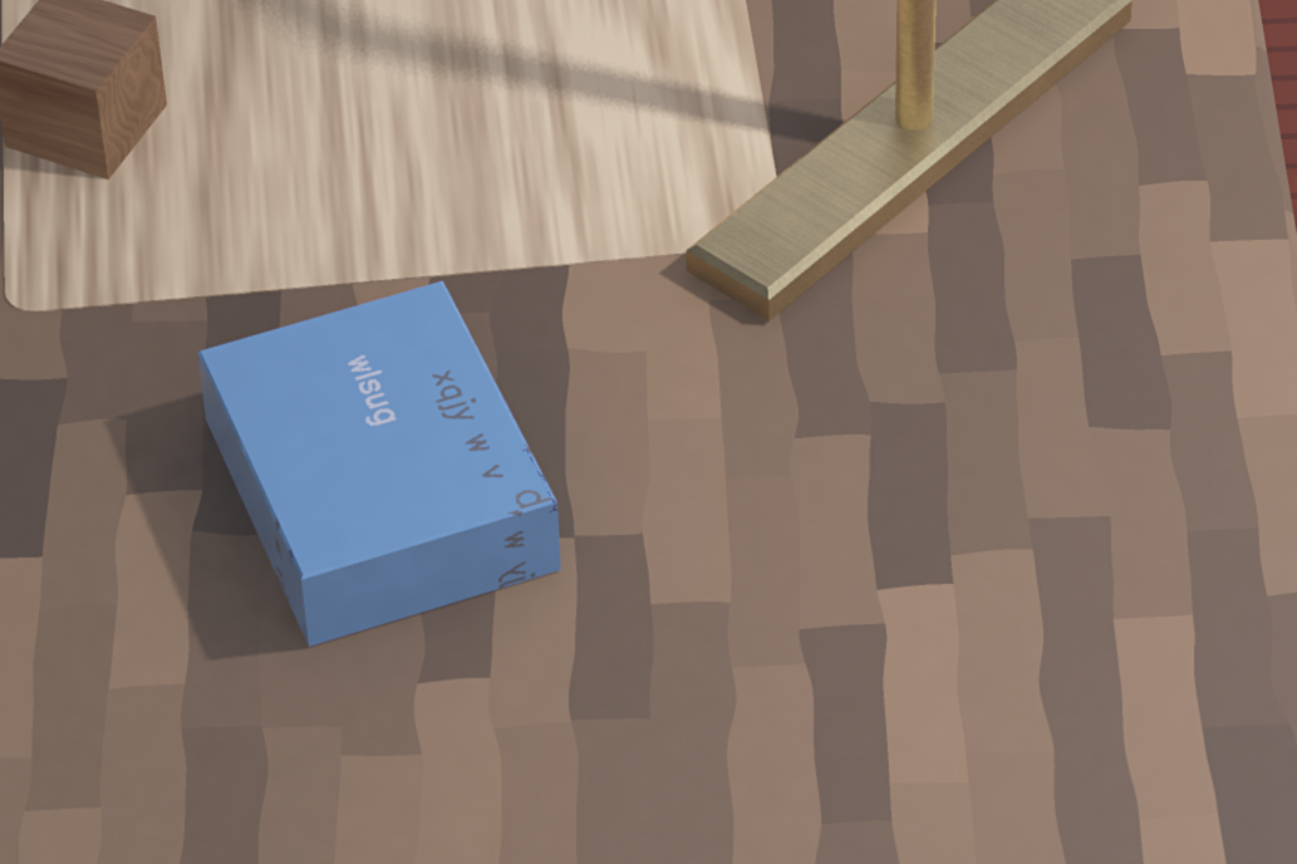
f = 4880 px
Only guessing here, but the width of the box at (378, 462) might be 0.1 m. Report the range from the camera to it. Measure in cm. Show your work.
True span ≈ 7.4 cm
Edges: (244, 501), (513, 420)
Apparent span = √((513 − 244)² + (501 − 420)²) = 281 px
Depth = focal length × true span / apparent span = 4880 × 7.4 / 281 = 128.5 cm
